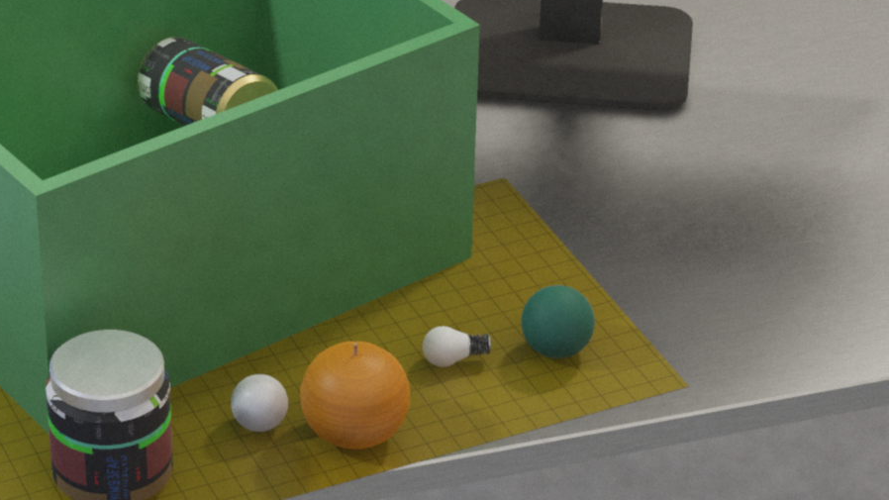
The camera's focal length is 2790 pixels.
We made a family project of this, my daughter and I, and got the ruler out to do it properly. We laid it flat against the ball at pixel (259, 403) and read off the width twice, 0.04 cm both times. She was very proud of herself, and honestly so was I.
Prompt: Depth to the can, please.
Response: 2.28 metres.

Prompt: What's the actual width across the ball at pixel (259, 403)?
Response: That 0.04 cm doesn't fit this picture. I'd estimate 0.04 metres.

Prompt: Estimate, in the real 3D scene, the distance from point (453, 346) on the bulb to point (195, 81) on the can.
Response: 0.32 metres.

